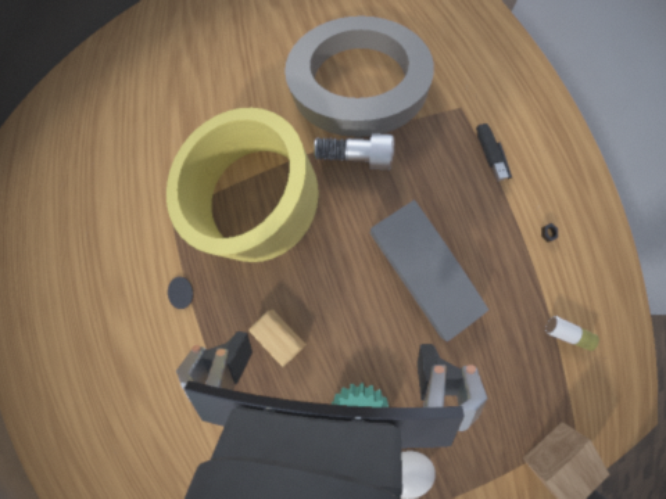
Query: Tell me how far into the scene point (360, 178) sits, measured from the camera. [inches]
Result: 8.3in.
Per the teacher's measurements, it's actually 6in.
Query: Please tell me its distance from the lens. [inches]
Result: 6in.
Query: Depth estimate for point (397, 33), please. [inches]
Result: 5.7in.
